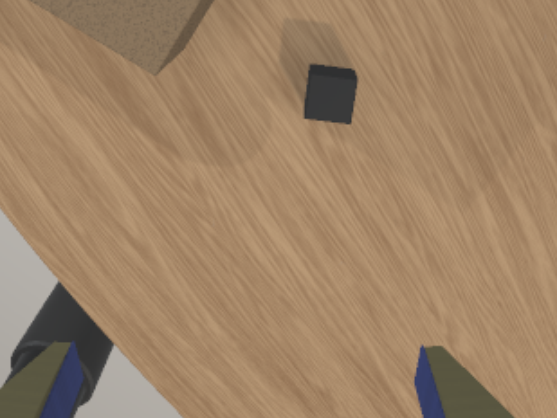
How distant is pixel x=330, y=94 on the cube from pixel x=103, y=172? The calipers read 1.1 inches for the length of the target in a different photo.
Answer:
Measured point to point, pixel x=330, y=94 on the cube and pixel x=103, y=172 are 7.6 inches apart.
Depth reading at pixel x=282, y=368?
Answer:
Seen from the camera, pixel x=282, y=368 lies at a depth of 21.2 inches.
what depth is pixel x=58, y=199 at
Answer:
The distance between the lens and pixel x=58, y=199 is 18.6 inches.
